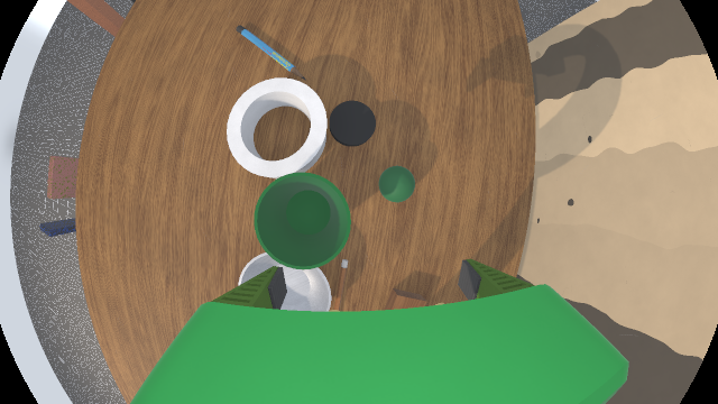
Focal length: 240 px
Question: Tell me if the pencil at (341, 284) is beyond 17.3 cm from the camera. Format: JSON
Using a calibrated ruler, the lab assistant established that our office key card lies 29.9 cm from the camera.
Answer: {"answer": true}

